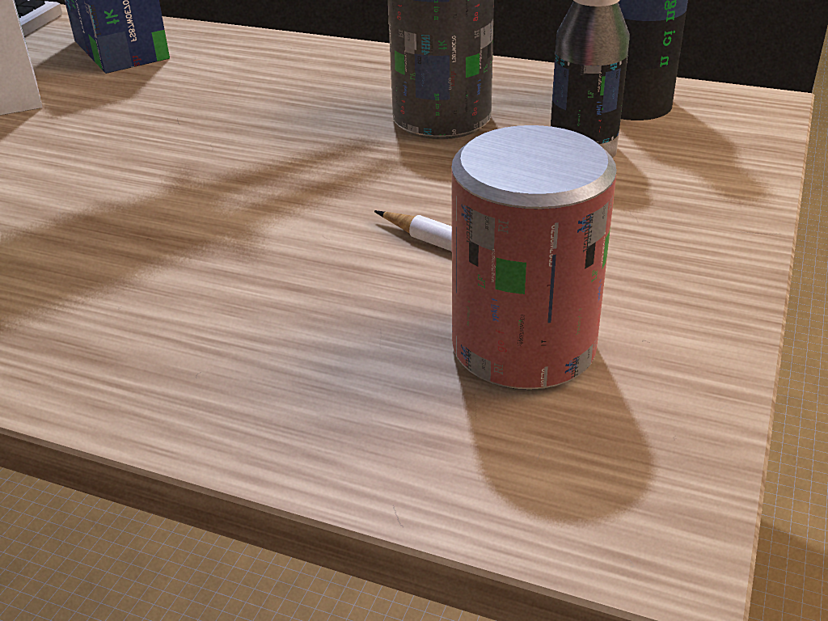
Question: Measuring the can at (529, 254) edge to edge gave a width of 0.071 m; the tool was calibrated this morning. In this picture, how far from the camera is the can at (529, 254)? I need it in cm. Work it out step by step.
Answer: Real size ≈ 7.1 cm (from the question)
Opposite edges: (452, 257), (606, 257)
Size in the image = 606 - 452 = 154 px
Focal length ≈ 950 px
Distance from the camera = focal length * real size / size in the image = 950 * 7.1 / 154 = 43.8 cm
